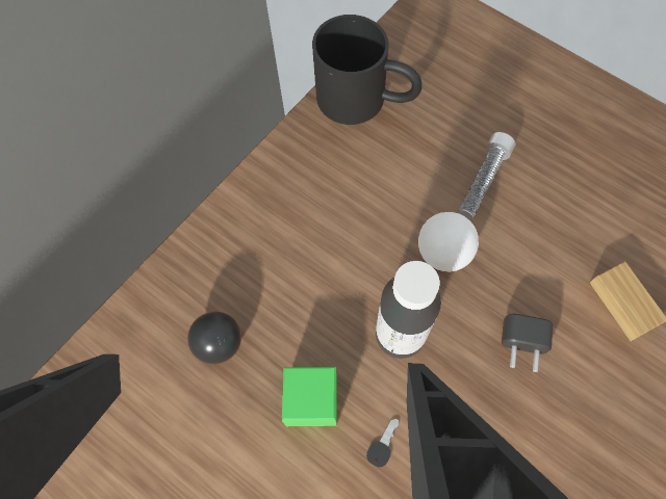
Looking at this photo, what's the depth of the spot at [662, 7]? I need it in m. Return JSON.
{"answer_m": 1.821}
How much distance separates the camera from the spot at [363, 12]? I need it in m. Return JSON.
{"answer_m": 1.831}
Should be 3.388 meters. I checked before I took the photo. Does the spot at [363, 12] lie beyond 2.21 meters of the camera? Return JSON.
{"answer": true}
